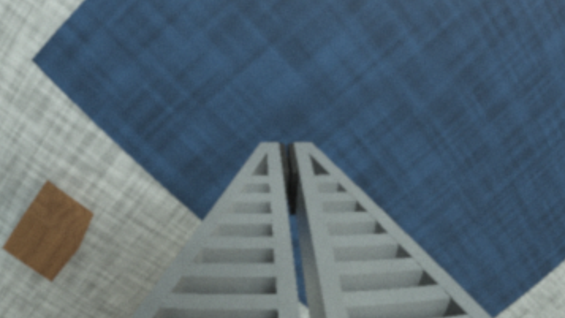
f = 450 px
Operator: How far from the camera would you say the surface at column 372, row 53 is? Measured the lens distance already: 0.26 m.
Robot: The camera is separated from the surface at column 372, row 53 by 0.26 m.
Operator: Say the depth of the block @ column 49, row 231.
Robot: The range from the camera to the block @ column 49, row 231 is 0.243 m.
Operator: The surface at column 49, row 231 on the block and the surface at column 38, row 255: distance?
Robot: Going straight from the surface at column 49, row 231 on the block to the surface at column 38, row 255 covers 0.023 m.
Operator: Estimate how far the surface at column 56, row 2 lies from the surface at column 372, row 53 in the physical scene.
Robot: The Euclidean distance from the surface at column 372, row 53 to the surface at column 56, row 2 measures 0.189 m.
